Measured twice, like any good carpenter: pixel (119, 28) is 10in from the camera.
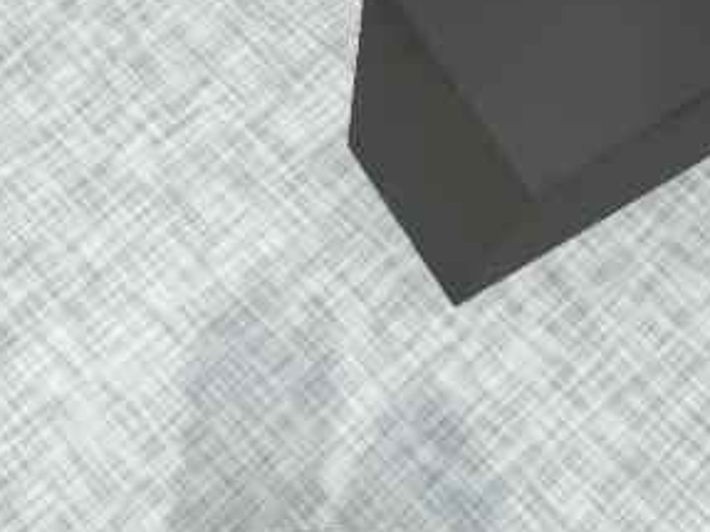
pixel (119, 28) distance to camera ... 10in
